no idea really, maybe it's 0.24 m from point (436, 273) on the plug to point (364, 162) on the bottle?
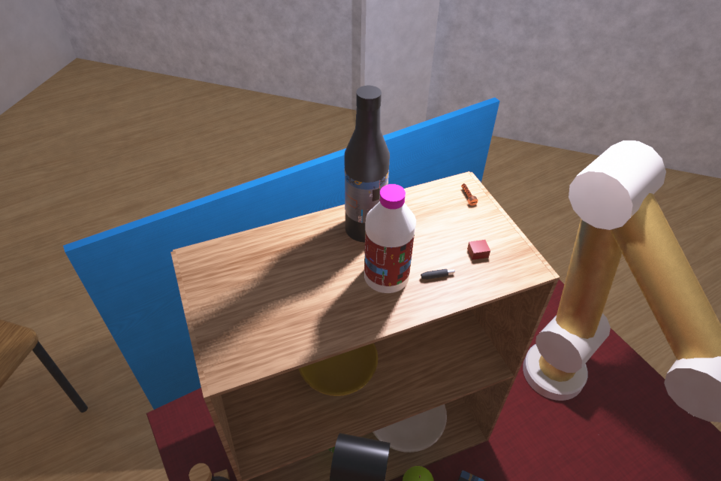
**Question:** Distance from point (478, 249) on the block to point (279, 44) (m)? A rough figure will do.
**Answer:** Approximately 2.67 m

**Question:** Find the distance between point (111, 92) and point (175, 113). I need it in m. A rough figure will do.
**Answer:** Approximately 0.5 m

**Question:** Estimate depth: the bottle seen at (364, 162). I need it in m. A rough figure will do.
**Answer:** Approximately 0.7 m

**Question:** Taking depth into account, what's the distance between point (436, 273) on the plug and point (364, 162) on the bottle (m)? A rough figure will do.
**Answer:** Approximately 0.18 m

